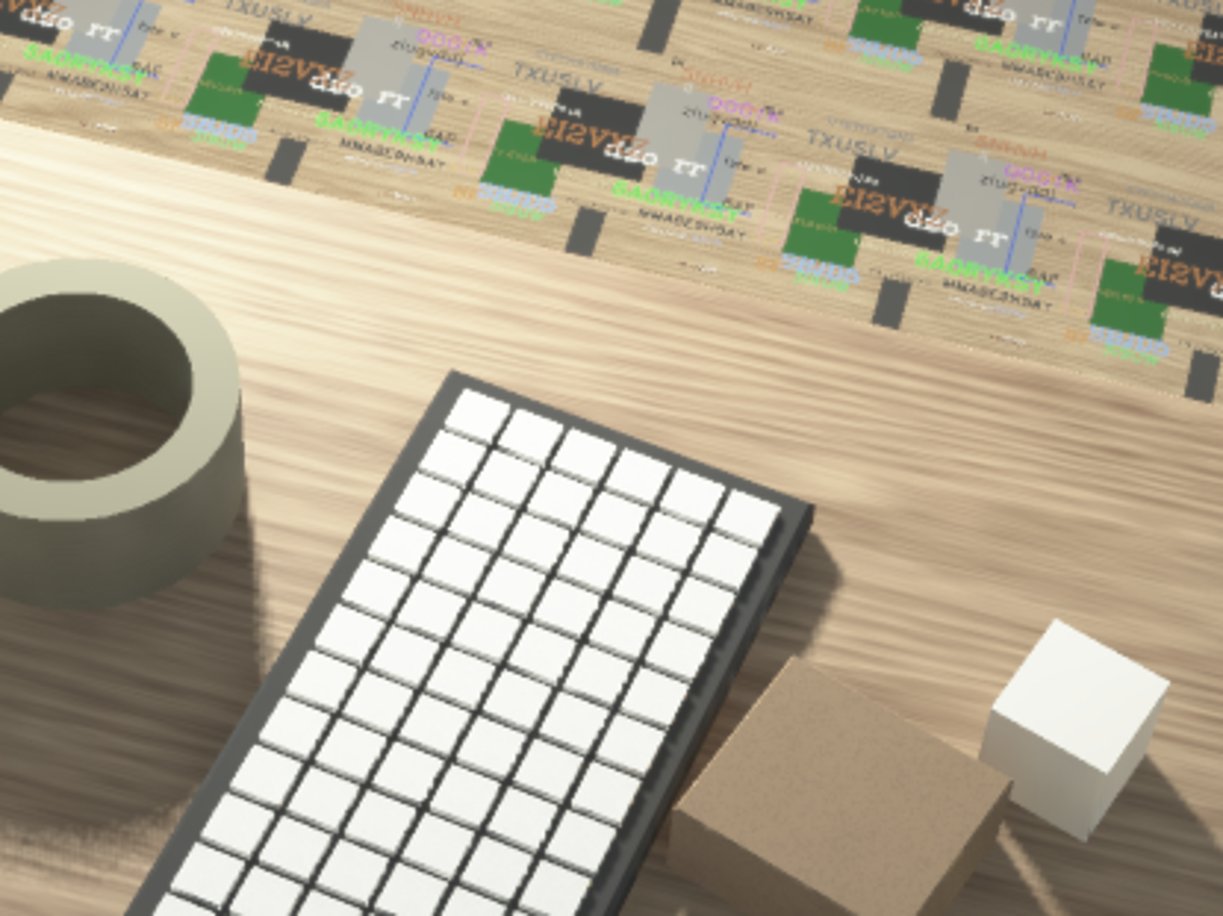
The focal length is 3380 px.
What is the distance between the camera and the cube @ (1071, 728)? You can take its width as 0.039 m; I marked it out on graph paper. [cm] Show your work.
Physical size = 3.9 cm (as stated)
Endpoints: (1004, 692), (1137, 768)
Apparent size = sqrt((1137 - 1004)^2 + (768 - 692)^2) = 153 px
Distance = focal length * physical size / apparent size = 3380 * 3.9 / 153 = 86.2 cm
